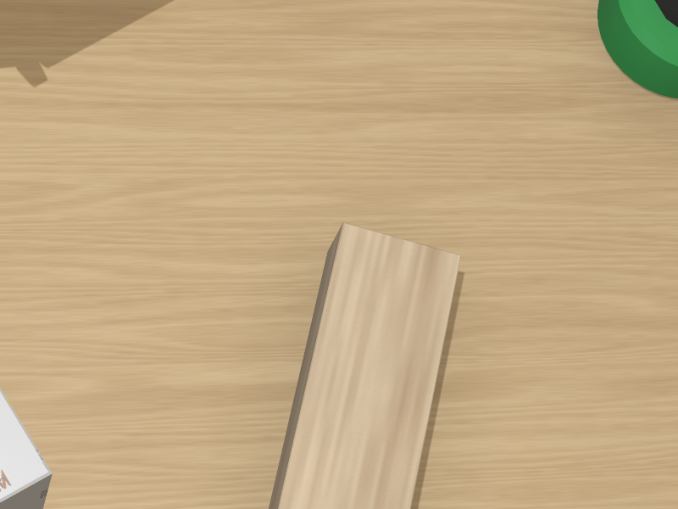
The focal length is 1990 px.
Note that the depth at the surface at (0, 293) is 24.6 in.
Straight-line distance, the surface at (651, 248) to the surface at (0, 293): 8.7 in.
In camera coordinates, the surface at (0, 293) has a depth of 24.6 in.
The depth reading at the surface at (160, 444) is 24.3 in.
